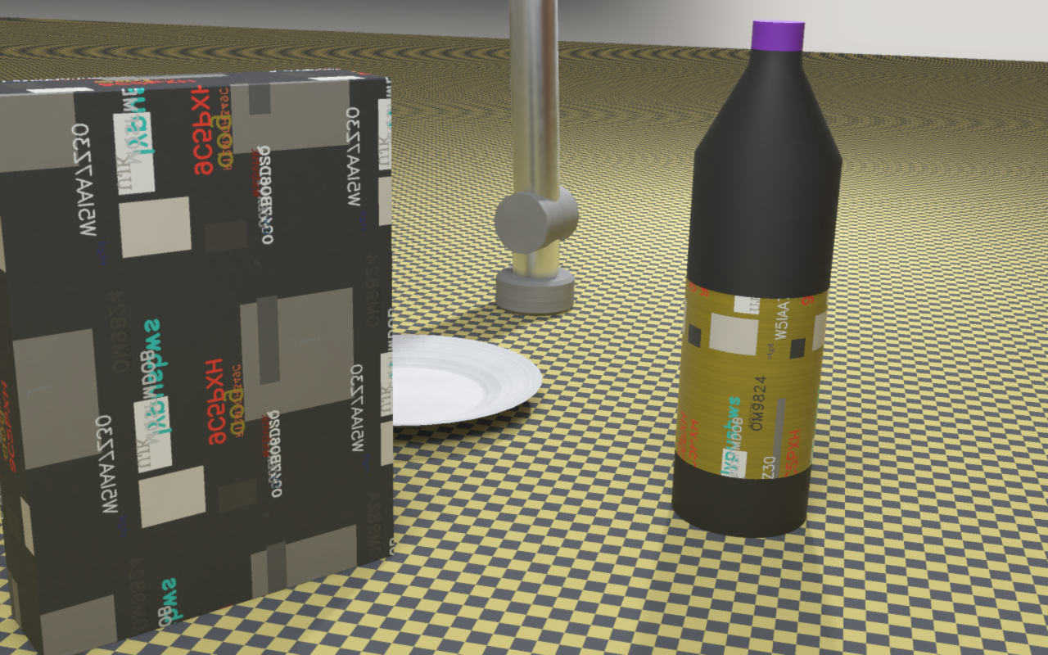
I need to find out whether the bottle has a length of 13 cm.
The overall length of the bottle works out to 31.3 cm.
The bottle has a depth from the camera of 72 cm.
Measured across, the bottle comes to 8.6 cm.
